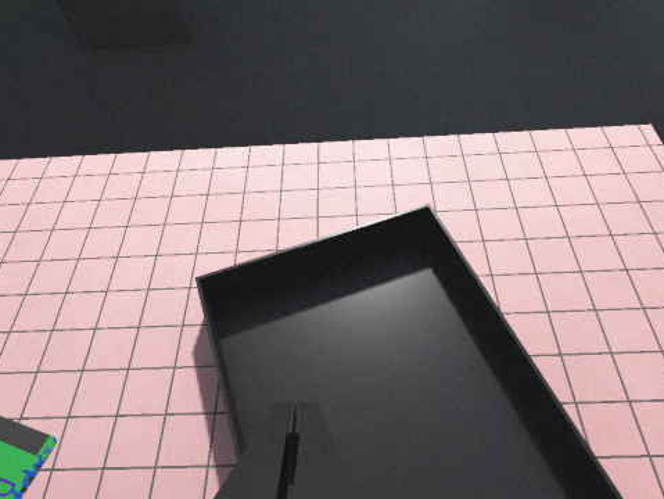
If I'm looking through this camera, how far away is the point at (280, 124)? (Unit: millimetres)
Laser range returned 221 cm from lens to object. 2210 mm
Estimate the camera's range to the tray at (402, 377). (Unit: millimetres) 386 mm
